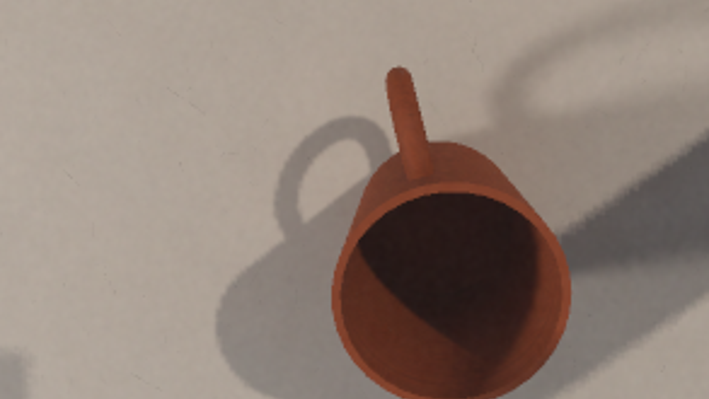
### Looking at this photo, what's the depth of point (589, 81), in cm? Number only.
30.2

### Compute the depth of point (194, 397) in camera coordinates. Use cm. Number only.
35.3

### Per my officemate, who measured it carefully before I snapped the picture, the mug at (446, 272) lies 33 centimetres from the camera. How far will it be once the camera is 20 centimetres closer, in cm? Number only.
13

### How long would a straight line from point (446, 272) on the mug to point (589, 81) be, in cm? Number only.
11.7

